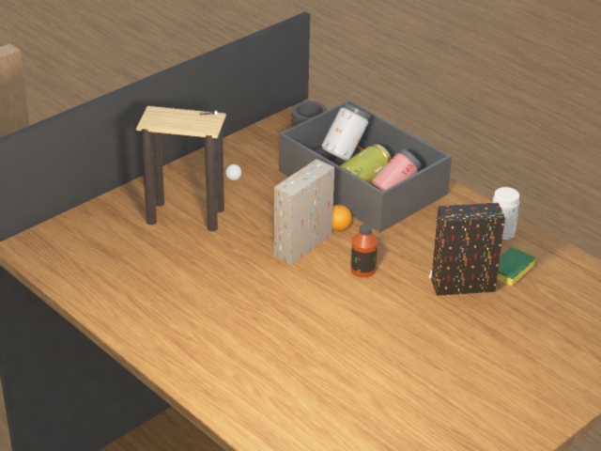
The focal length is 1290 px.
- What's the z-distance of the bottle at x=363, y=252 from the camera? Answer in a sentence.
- The bottle at x=363, y=252 sits 3.08 meters from the camera.
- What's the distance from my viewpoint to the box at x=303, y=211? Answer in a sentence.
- The box at x=303, y=211 sits 3.11 meters from the camera.
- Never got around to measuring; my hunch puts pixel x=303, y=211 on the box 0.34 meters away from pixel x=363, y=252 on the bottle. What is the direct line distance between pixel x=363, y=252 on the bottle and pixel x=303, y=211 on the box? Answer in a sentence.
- The 3D distance between pixel x=363, y=252 on the bottle and pixel x=303, y=211 on the box comes to 0.18 meters.
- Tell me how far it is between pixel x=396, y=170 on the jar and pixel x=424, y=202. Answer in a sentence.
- The 3D distance between pixel x=396, y=170 on the jar and pixel x=424, y=202 comes to 0.12 meters.
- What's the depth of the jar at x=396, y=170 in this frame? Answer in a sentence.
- The scene depth at the jar at x=396, y=170 is 3.33 meters.
